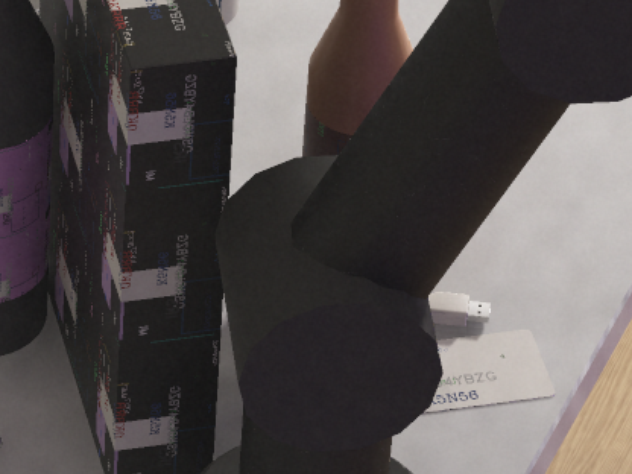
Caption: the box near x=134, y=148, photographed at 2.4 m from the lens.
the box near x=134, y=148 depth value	2.4 m
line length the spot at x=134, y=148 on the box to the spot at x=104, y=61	0.05 m
